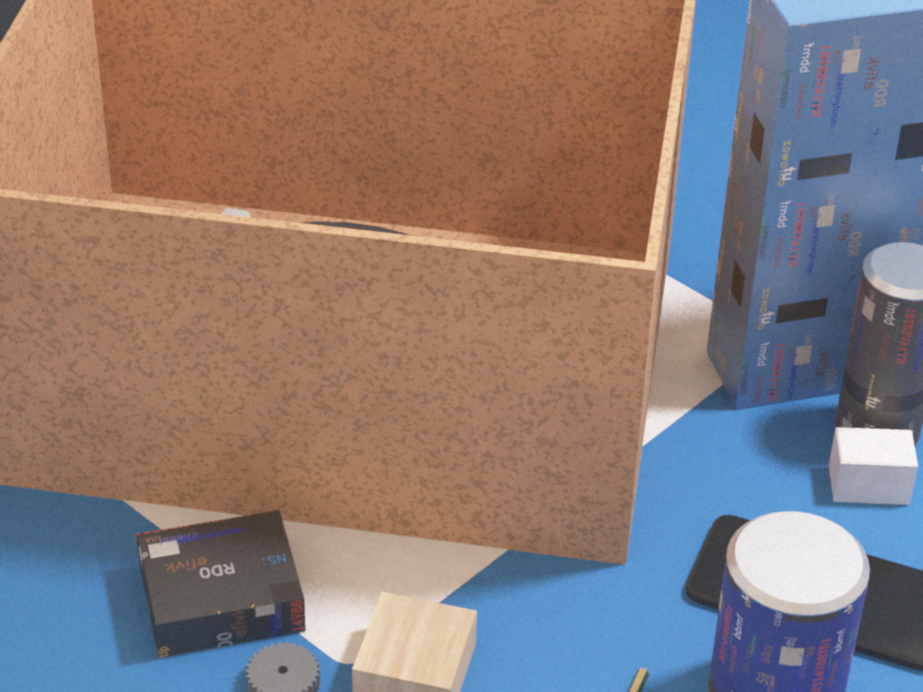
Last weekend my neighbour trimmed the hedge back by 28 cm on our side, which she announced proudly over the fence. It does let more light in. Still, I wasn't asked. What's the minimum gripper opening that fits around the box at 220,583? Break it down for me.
Depth ~ 121.1 cm
Endpoints: (145, 596), (295, 569)
Apparent span = sqrt((295 - 145)**2 + (596 - 569)**2) = 152 px
Focal length ~ 2170 px
Physical span = depth * apparent span / focal length = 121.1 * 152 / 2170 = 8.5 cm
